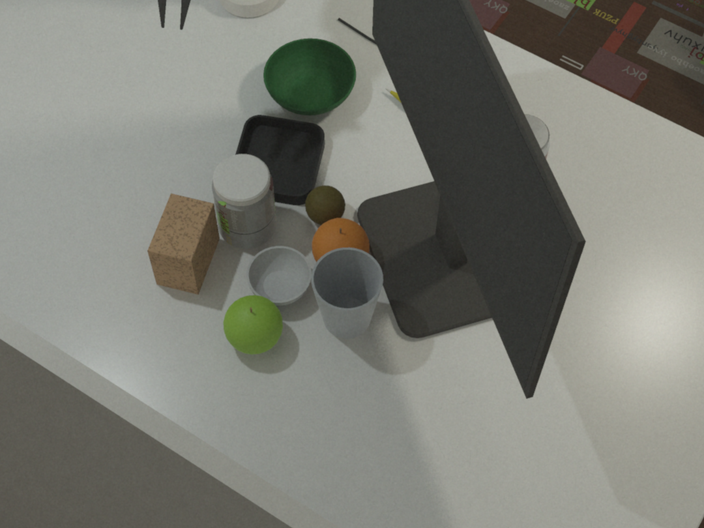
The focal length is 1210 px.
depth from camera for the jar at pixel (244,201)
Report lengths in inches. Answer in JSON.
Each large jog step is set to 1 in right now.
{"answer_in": 60.2}
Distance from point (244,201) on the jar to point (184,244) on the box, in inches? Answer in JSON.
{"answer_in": 3.7}
